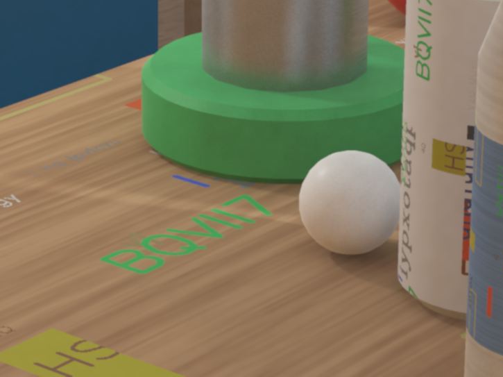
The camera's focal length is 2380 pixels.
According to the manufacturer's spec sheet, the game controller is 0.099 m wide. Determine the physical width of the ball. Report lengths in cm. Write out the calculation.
Distance from the camera ~ 97.0 cm
Endpoints: (300, 202), (399, 202)
Apparent span = 399 - 300 = 99 px
True span = distance from the camera * apparent span / focal length = 97.0 * 99 / 2380 = 4.0 cm
